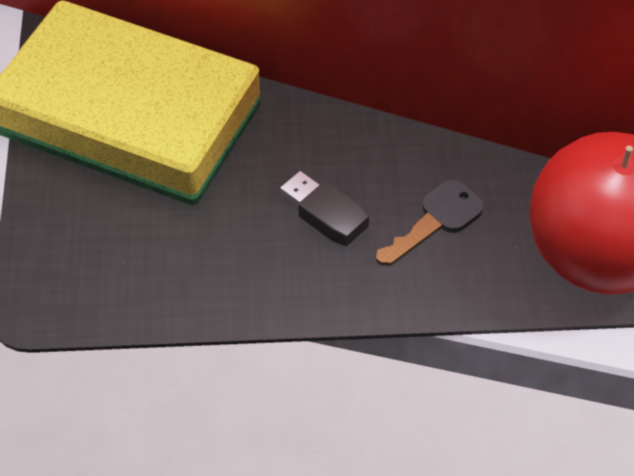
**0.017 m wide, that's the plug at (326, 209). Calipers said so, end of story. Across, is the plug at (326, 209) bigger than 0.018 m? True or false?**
false

